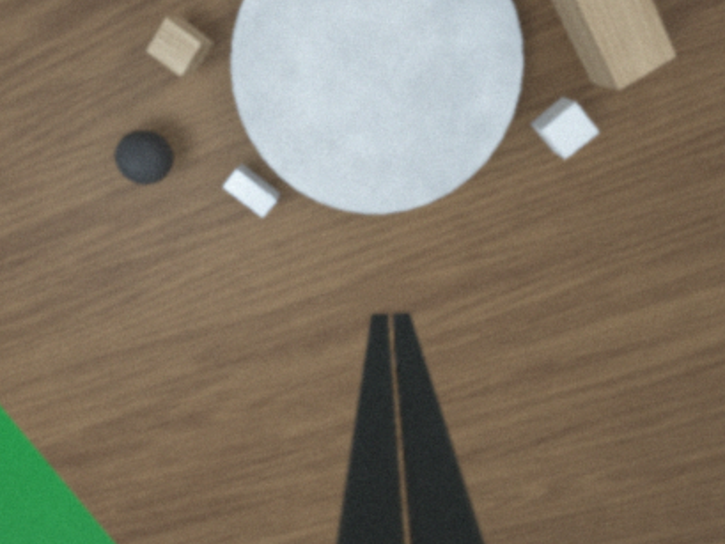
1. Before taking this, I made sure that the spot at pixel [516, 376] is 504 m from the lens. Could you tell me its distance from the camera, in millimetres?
504 m can't be right. It looks like about 504 mm.
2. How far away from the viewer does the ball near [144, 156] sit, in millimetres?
About 372 mm
